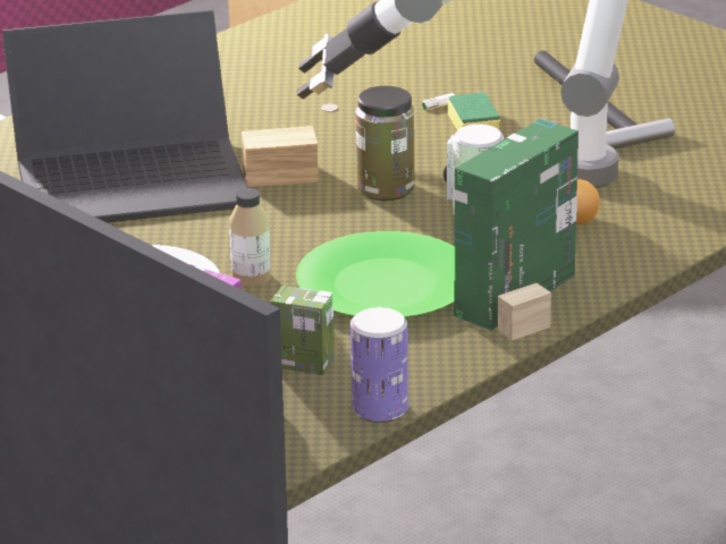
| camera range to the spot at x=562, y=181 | 3.26 meters |
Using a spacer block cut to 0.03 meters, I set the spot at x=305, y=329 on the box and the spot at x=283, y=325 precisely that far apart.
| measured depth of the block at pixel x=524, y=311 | 3.32 meters |
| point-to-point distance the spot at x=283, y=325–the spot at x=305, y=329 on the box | 0.03 meters |
